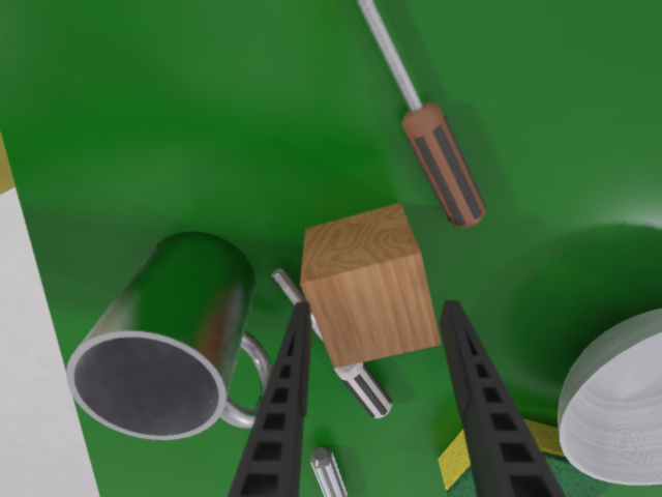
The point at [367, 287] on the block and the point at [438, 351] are 12.4cm apart.
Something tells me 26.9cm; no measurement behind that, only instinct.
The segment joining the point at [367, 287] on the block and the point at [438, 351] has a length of 12.4cm.
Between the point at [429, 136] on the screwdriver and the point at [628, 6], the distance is 10.3cm.
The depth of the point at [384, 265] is 18cm.
